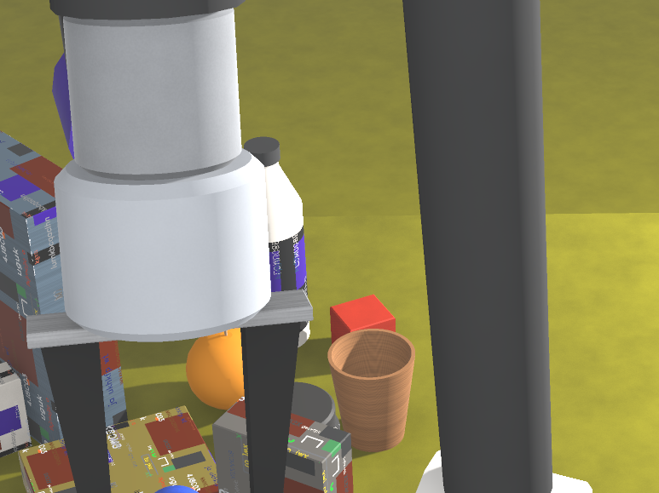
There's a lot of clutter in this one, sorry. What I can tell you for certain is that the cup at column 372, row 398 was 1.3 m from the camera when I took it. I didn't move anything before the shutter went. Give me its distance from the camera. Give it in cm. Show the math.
Depth: about 130.0 cm, as given
So the depth is 130.0 cm.
